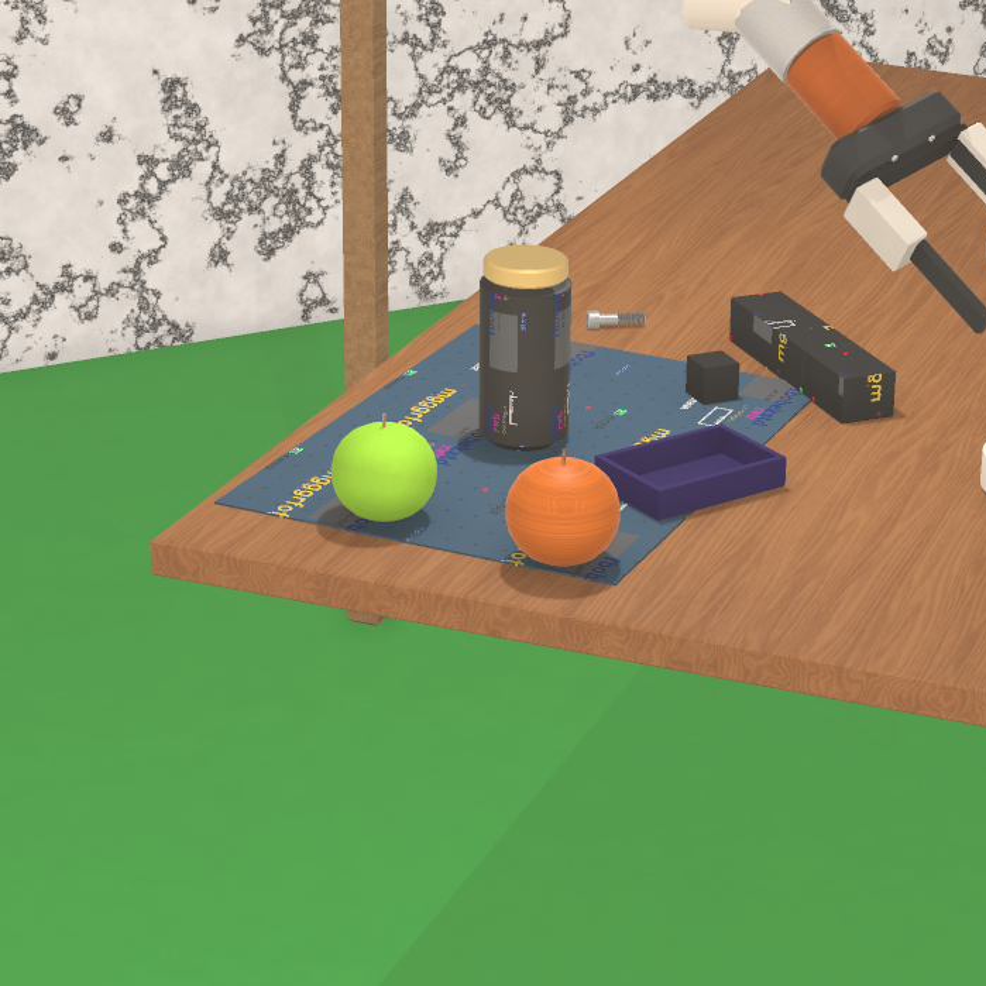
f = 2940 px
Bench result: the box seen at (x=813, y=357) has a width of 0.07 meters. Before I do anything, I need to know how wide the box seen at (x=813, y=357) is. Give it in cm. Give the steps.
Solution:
Physical size = 7.0 cm (your figure)
No estimate is needed, so the answer is 7.0 cm.
